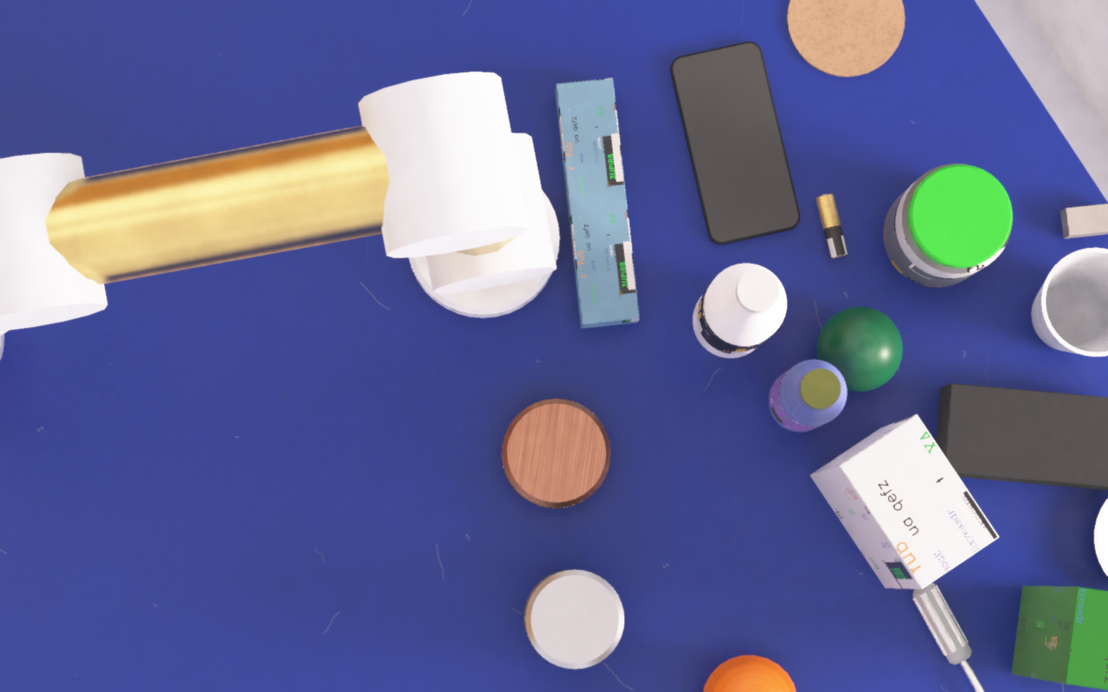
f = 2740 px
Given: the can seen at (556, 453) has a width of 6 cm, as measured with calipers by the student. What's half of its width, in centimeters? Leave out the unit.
3

